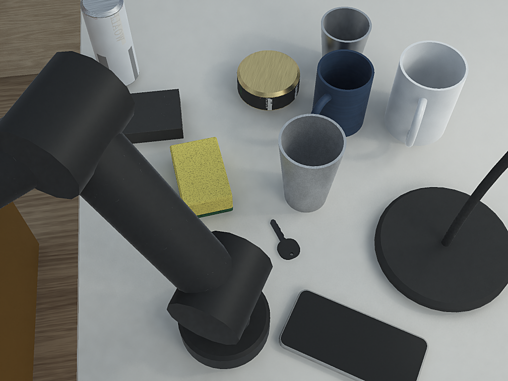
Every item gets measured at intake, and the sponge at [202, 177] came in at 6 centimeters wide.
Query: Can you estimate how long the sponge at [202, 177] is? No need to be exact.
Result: 10 centimeters
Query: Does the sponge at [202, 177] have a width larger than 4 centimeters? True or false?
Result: true
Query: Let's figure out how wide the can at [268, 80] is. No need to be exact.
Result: 8 centimeters
